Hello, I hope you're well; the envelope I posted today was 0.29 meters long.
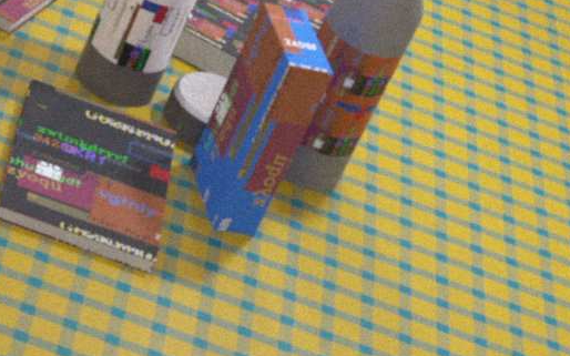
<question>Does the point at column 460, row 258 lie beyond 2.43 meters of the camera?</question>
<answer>no</answer>
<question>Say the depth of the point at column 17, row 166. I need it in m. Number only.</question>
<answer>1.74</answer>
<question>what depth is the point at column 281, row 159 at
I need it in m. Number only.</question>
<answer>1.77</answer>
